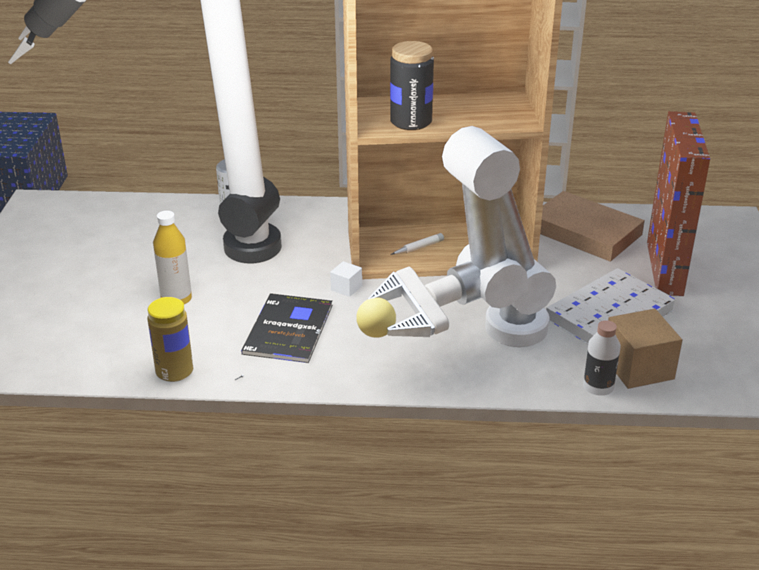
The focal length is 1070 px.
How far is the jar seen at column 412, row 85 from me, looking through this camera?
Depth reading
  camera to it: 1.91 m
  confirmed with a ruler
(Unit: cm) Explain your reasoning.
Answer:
Distance from the camera = 191.0 cm (your figure)
No estimate is needed, so the answer is 191.0 cm.
